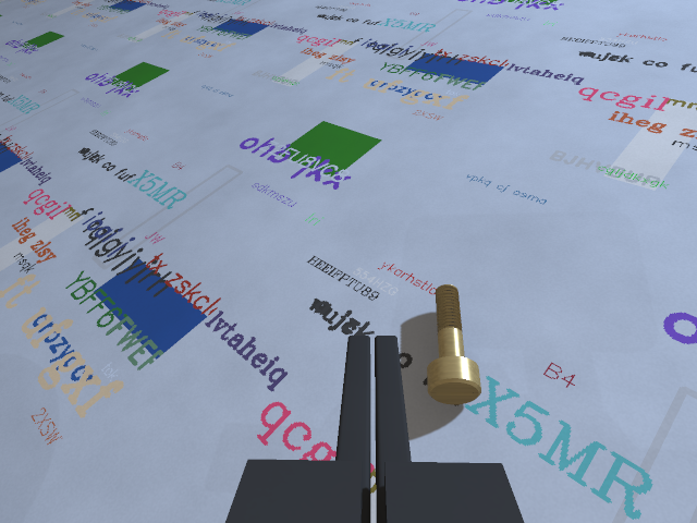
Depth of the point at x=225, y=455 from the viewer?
14 centimetres.
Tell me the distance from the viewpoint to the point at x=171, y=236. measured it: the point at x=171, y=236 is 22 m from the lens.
22 m can't be right. It looks like about 22 centimetres.
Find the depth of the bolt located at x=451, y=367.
13 centimetres.
